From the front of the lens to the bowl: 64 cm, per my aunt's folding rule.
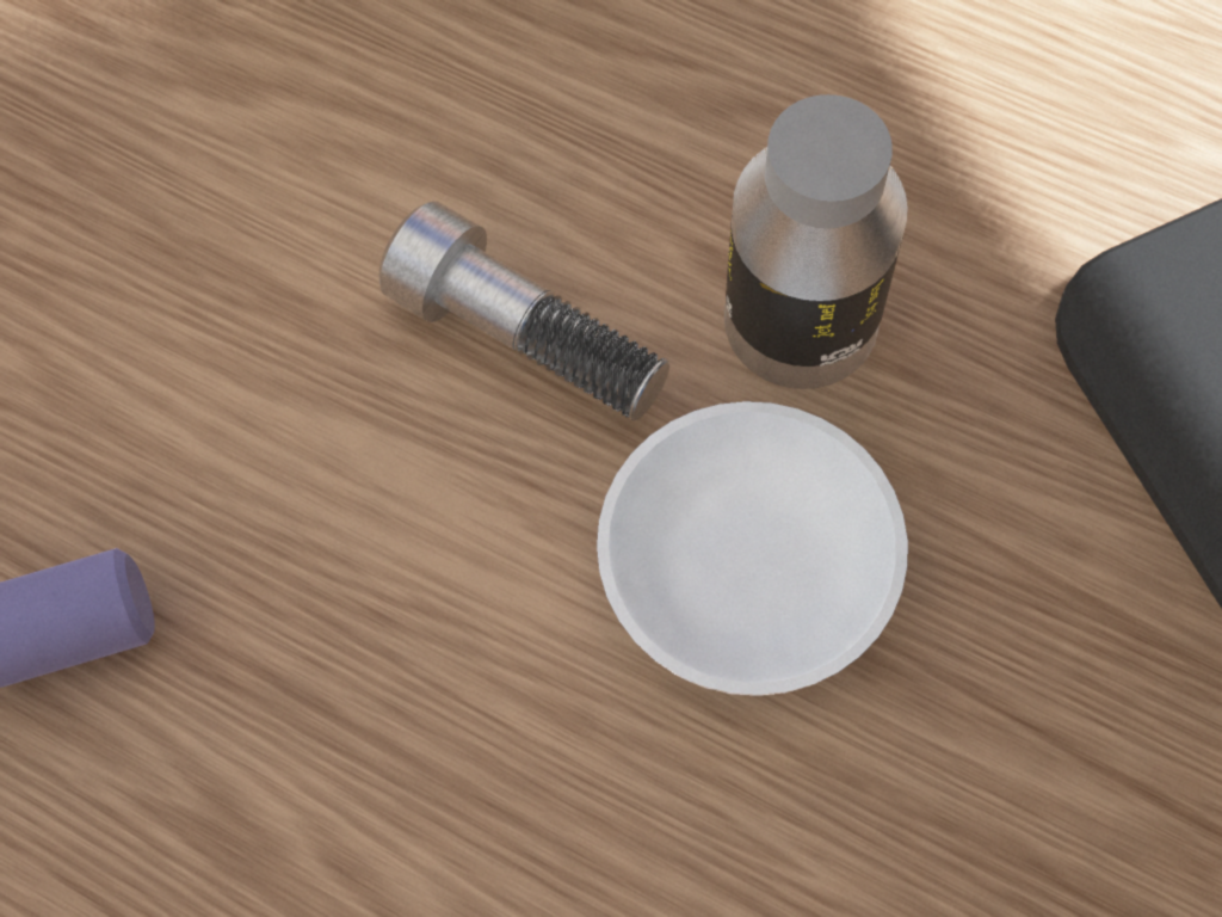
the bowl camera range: 64 cm.
